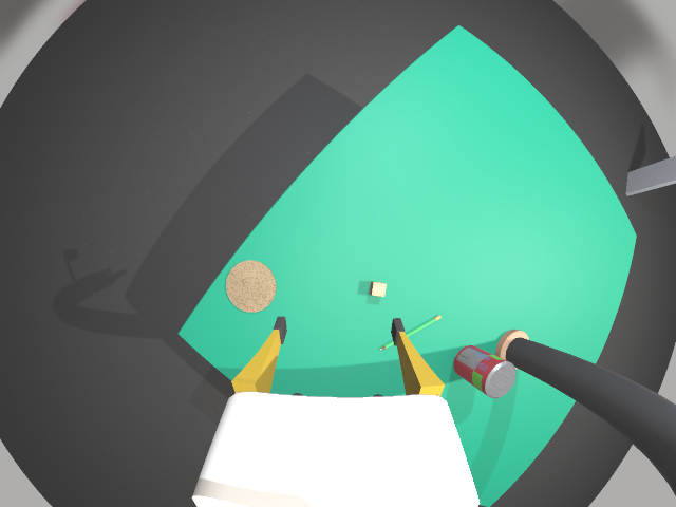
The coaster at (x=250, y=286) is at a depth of 438 mm.
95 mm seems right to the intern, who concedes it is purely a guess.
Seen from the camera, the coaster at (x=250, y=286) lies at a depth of 438 mm.
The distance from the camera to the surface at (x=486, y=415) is 458 mm.
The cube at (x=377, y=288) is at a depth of 435 mm.
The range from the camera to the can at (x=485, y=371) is 355 mm.
